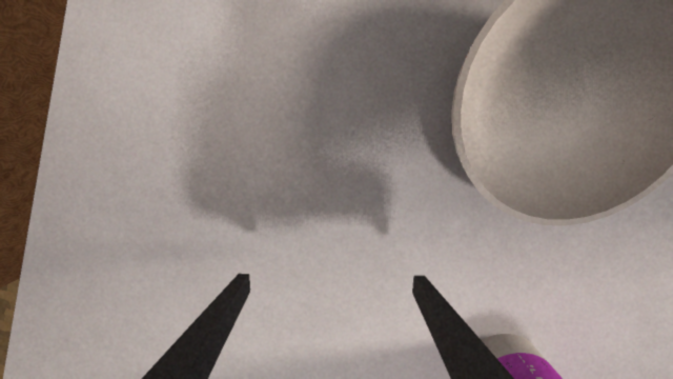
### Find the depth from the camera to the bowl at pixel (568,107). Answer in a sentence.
The distance from the camera to the bowl at pixel (568,107) is 134 mm.

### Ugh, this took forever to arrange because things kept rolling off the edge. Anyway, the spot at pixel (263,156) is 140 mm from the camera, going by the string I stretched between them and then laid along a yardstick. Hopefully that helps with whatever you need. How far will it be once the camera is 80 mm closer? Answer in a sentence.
That comes to 60 mm.

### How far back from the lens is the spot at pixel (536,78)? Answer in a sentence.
In camera coordinates, the spot at pixel (536,78) has a depth of 126 mm.

